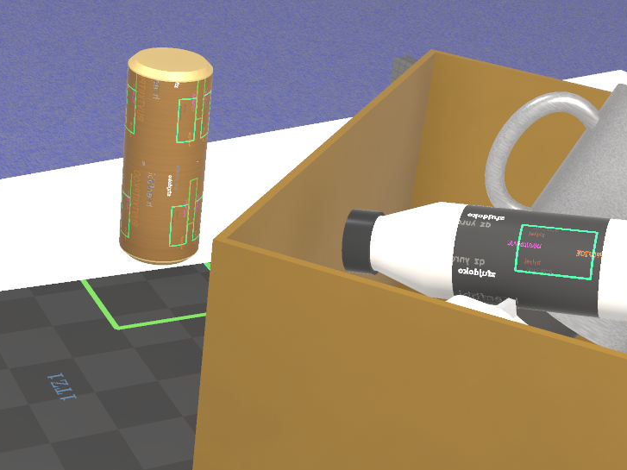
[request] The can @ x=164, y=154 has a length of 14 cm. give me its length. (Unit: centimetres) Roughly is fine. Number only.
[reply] 14
